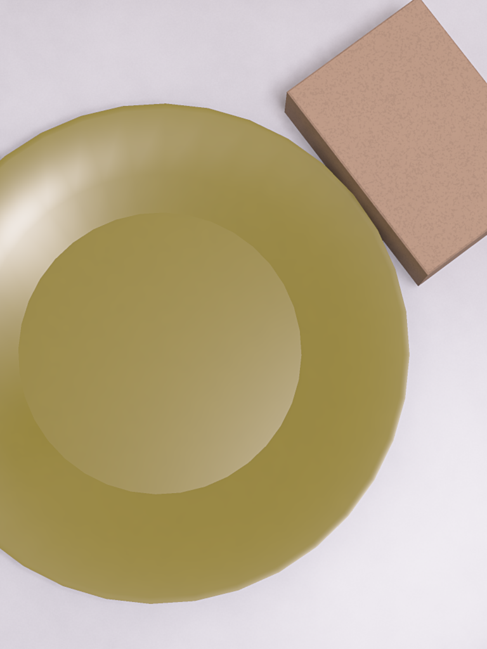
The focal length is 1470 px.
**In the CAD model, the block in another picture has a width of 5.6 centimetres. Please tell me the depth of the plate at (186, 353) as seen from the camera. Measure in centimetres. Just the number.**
71.1

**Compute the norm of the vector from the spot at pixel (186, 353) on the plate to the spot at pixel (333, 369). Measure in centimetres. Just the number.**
7.2

